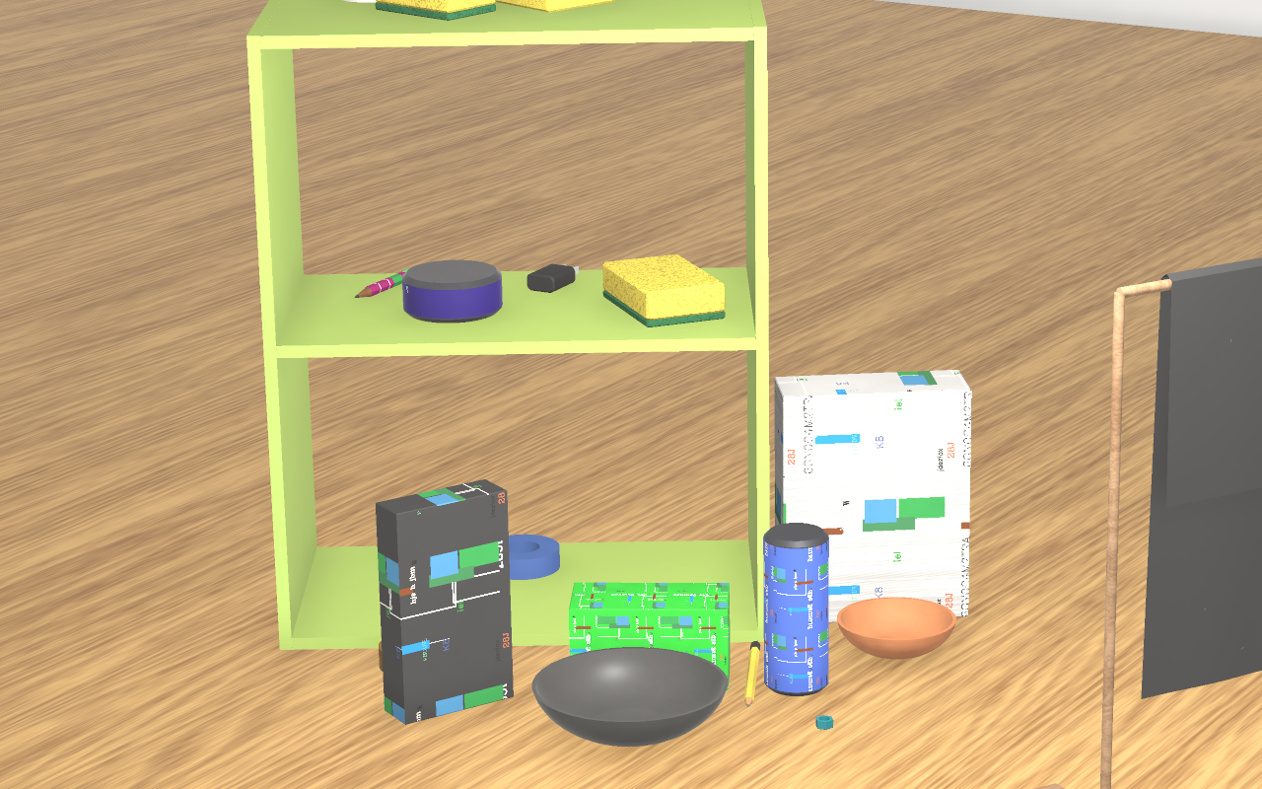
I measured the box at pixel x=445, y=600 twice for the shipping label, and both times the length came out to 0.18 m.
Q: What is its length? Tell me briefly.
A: 0.18 m, as you mentioned.
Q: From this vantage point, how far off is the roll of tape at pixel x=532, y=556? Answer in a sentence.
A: It's 2.75 m away.
